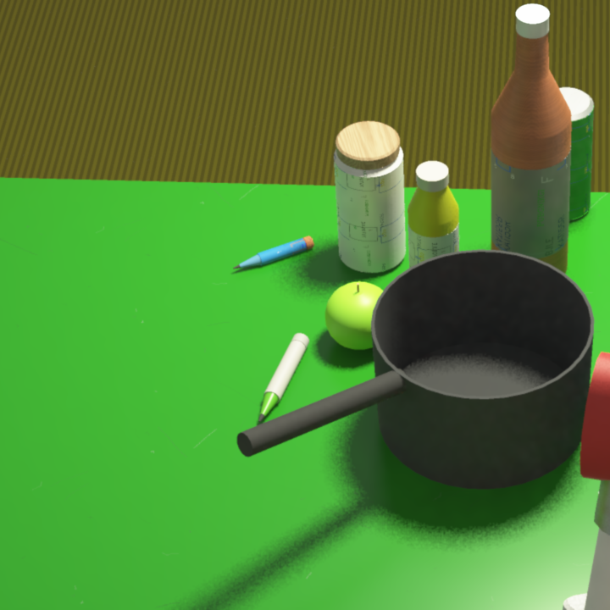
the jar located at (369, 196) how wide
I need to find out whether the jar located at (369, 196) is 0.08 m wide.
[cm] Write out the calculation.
Distance from the camera ≈ 235.8 cm
Endpoints: (337, 198), (403, 196)
Apparent span = √((403 - 337)² + (198 - 196)²) = 66 px
Focal length ≈ 2450 px
Actual span = distance from the camera · apparent span / focal length = 235.8 · 66 / 2450 = 6.4 cm
